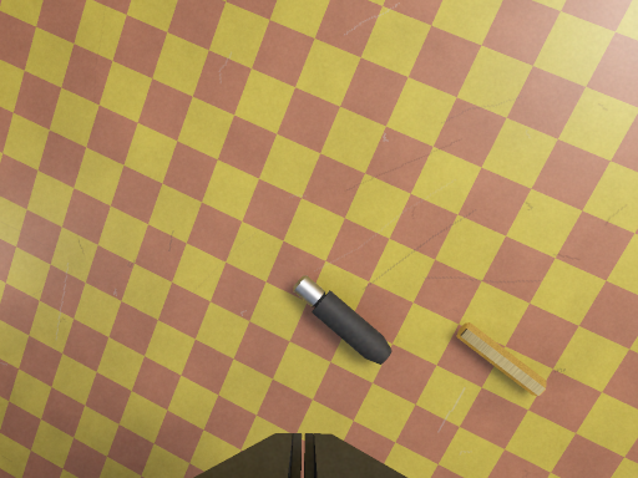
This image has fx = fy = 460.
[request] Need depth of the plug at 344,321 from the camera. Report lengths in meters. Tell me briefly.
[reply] Around 0.205 m.
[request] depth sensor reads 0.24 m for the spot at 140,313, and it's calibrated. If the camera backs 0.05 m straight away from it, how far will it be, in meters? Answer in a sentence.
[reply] That would be 0.29 m.
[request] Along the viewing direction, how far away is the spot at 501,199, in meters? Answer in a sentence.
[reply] It's 0.197 m away.
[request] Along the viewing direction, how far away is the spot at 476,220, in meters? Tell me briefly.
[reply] 0.201 m from the camera.
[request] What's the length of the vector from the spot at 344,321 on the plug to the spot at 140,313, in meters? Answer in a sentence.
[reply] It comes to 0.111 m.
